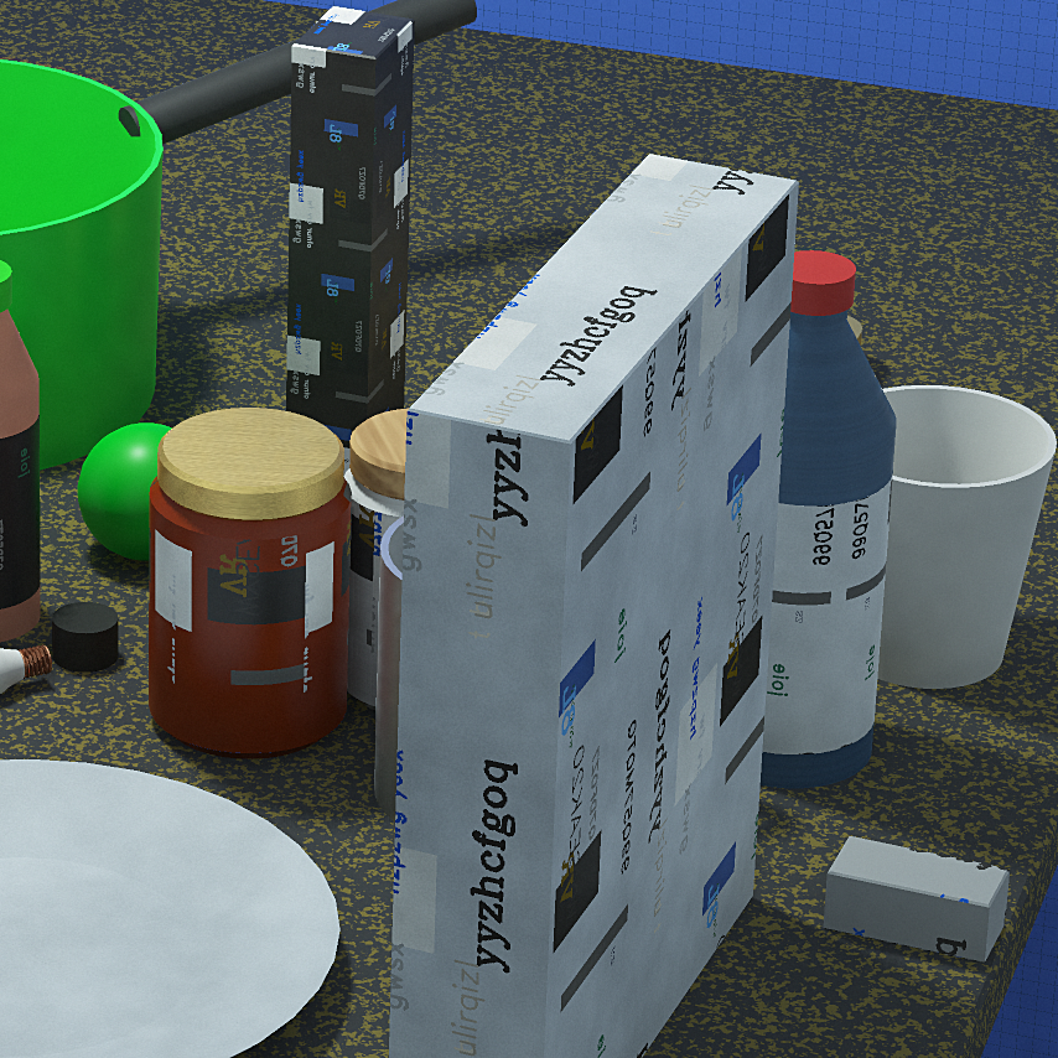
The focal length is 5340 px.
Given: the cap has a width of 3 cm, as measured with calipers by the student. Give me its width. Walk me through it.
True span = 3.0 cm (given)
There's nothing to calculate: the width is 3.0 cm.
